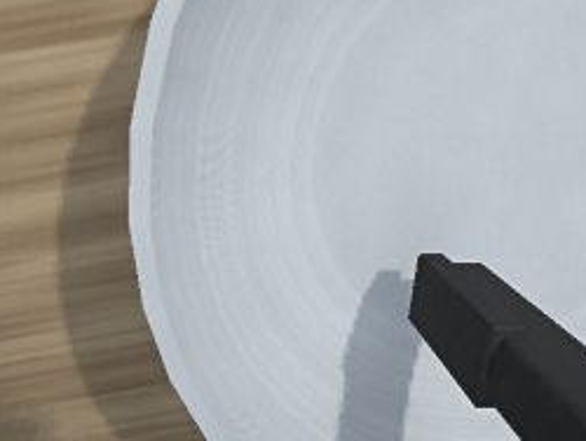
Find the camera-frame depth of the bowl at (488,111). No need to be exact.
12 cm.
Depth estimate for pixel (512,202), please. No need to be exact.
13 cm.
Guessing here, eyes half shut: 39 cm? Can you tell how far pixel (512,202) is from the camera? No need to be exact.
13 cm.
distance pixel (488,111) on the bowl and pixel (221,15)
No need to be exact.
6 cm.
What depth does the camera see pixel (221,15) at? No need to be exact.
8 cm.
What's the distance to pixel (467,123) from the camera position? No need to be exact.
12 cm.
